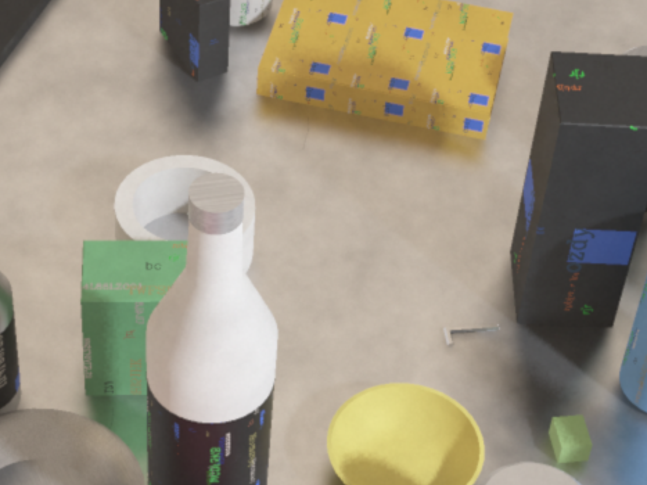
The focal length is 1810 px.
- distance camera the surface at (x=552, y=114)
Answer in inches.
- approximately 47 inches
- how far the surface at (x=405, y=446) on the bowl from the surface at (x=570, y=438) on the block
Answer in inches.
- approximately 4 inches
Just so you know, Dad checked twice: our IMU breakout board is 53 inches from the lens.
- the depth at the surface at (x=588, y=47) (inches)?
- approximately 60 inches
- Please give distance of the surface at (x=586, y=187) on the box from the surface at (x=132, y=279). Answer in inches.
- approximately 12 inches
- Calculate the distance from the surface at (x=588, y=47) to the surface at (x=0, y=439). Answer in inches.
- approximately 25 inches
